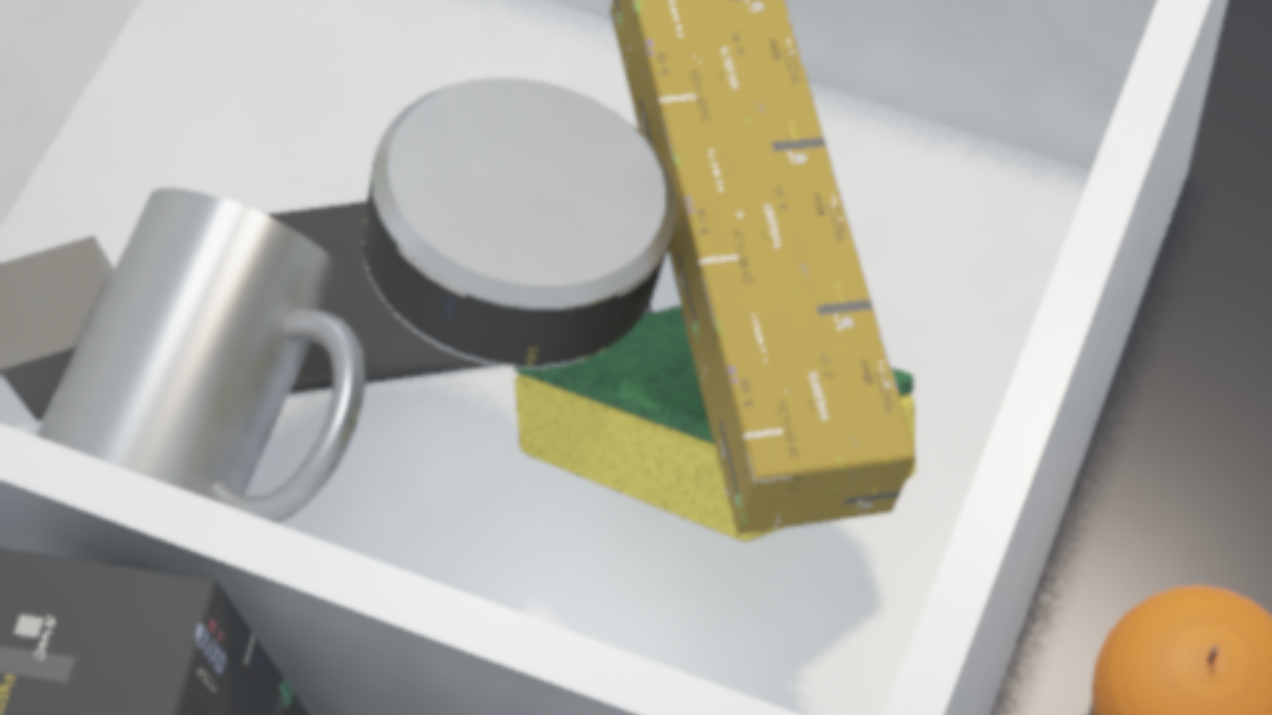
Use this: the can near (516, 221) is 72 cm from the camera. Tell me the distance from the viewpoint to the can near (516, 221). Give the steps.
Distance from the camera ~ 72.0 cm (your figure)
Answer: 72.0 cm
